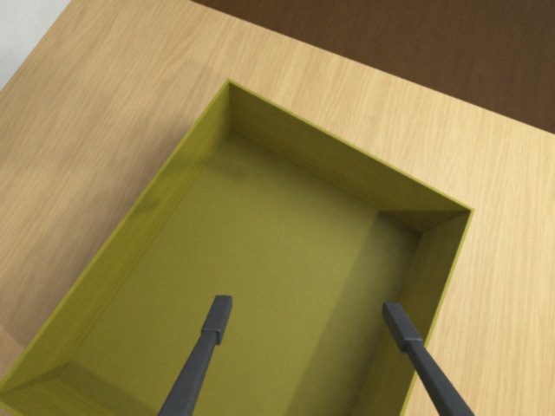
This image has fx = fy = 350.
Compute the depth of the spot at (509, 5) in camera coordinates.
58.4 inches
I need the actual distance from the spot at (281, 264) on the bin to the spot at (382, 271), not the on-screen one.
3.7 inches
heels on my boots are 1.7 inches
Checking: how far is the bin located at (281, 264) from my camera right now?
12.3 inches
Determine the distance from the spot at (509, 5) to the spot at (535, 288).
65.4 inches
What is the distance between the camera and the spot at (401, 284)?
12.6 inches
